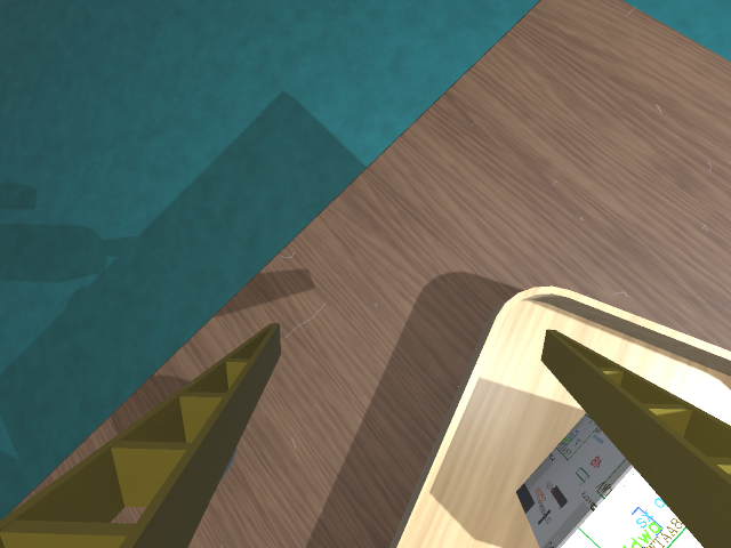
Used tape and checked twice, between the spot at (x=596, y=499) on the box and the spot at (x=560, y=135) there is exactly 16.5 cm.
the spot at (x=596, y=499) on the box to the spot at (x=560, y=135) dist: 16.5 cm
